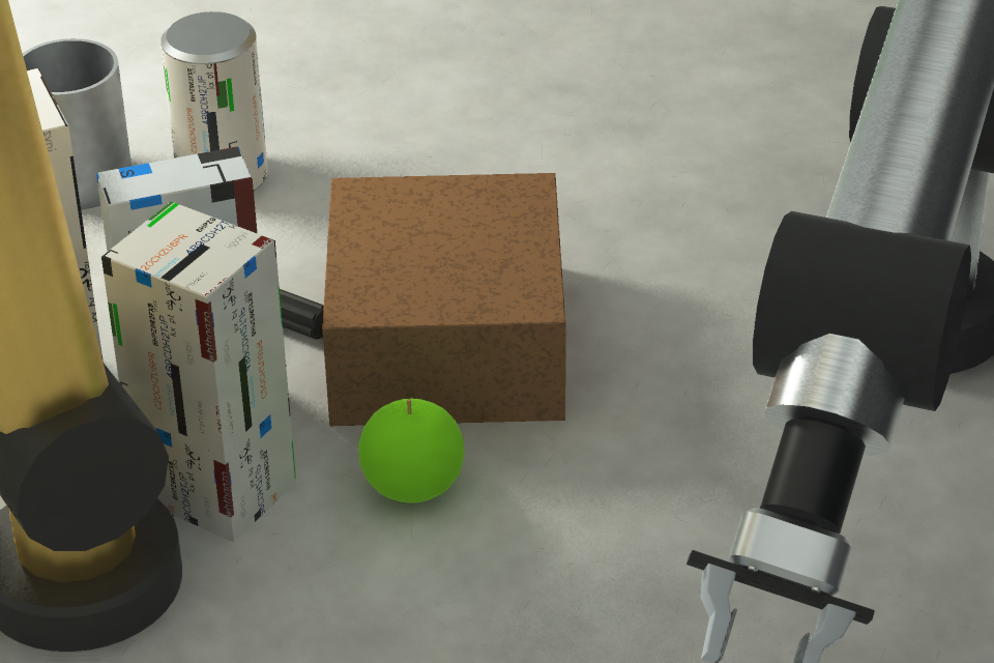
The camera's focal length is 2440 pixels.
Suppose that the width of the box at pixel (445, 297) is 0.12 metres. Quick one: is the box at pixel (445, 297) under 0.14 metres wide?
Yes
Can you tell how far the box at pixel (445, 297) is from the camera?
~1.22 metres
